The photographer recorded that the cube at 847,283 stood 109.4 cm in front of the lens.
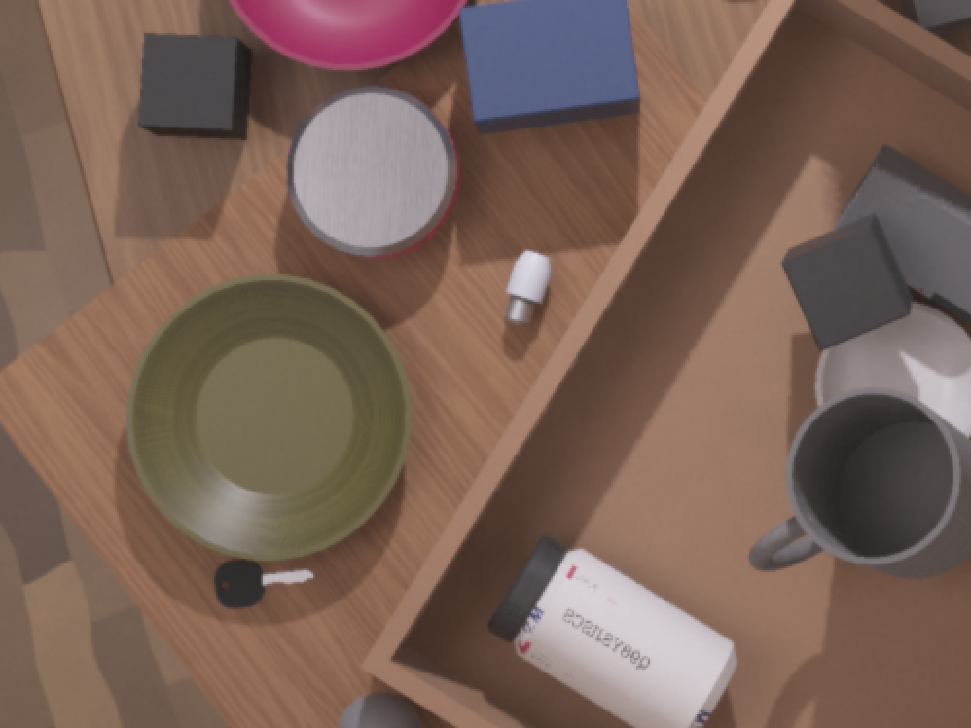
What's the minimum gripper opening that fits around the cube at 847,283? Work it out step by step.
Depth = 109.4 cm (given)
Edge pixels: (798, 303), (896, 261)
Size in pixels = √((896 − 798)² + (303 − 261)²) = 107 px
Focal length ≈ 2310 px
Real size = depth × size in pixels / focal length = 109.4 × 107 / 2310 = 5.1 cm
